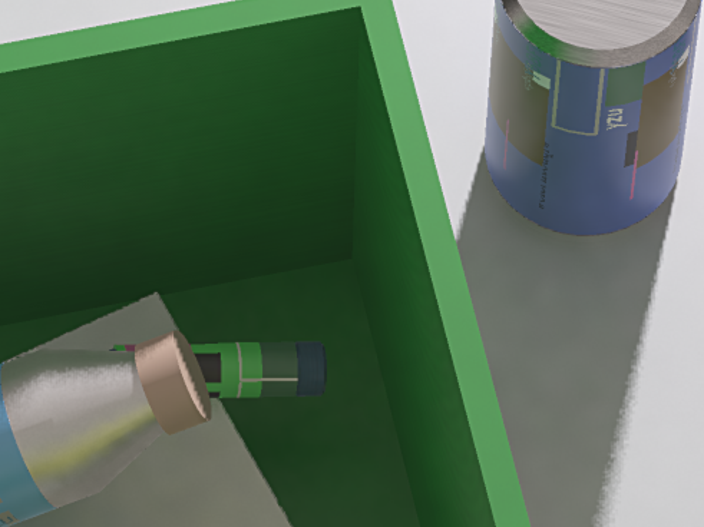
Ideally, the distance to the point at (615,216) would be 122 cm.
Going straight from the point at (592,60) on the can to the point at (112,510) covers 21 cm.
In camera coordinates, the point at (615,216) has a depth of 209 cm.
